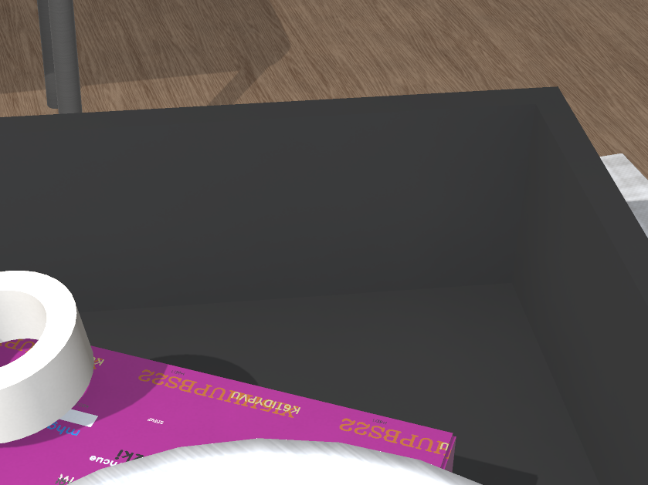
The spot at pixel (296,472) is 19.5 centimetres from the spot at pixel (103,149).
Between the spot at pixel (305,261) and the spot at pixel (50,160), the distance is 9.4 centimetres.
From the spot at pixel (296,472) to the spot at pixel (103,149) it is 19.5 centimetres.
